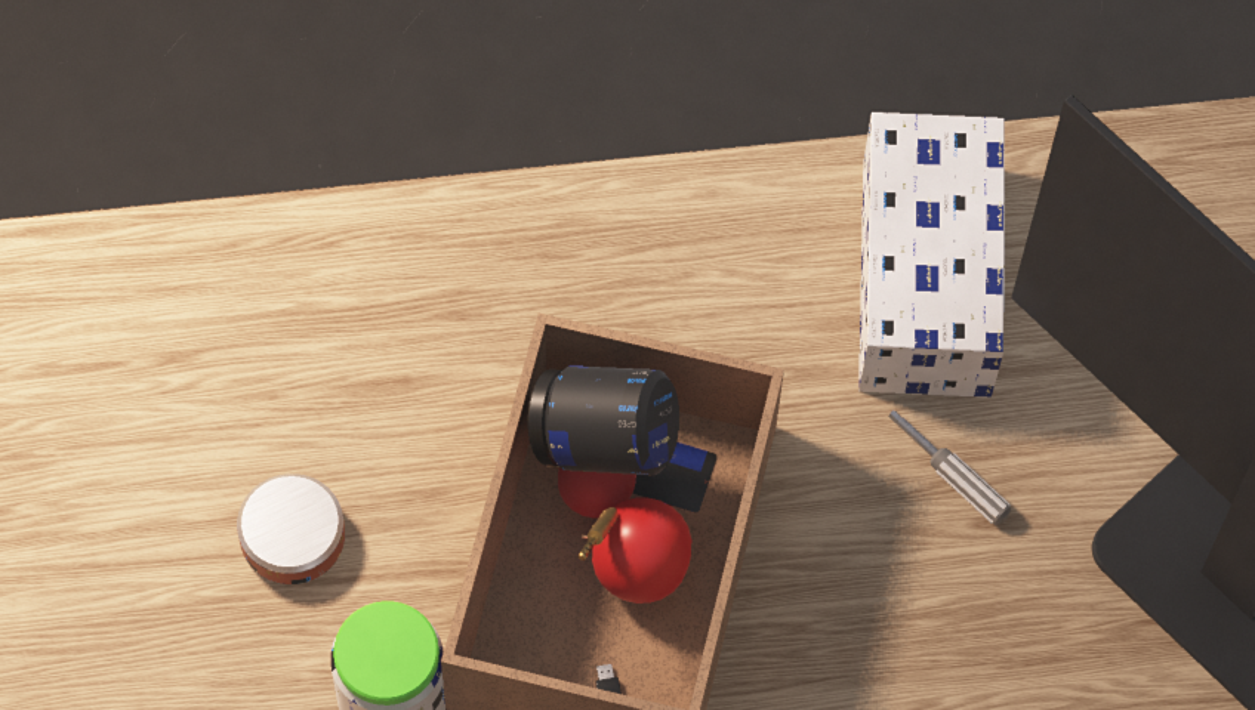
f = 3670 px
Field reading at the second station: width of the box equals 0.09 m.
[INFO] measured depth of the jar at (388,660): 2.22 m
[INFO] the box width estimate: 0.09 m
